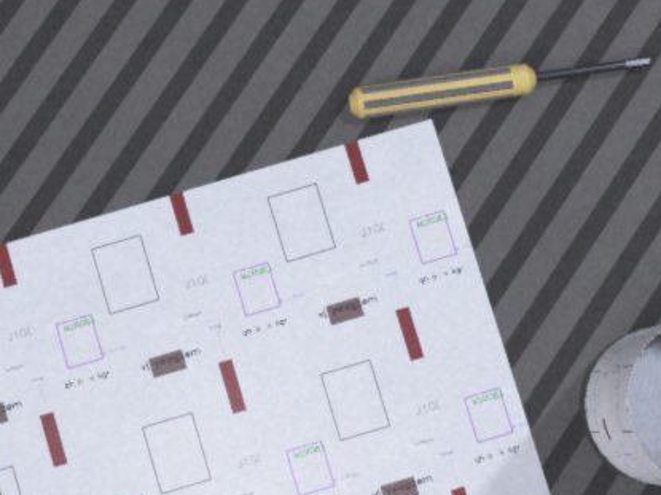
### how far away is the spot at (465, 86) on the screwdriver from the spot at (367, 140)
Roughly 1.8 inches in a straight line.

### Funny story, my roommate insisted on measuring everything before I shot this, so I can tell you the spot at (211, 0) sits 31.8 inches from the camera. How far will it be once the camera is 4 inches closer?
It works out to 27.8 inches.

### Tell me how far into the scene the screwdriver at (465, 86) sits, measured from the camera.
It's 31.4 inches away.

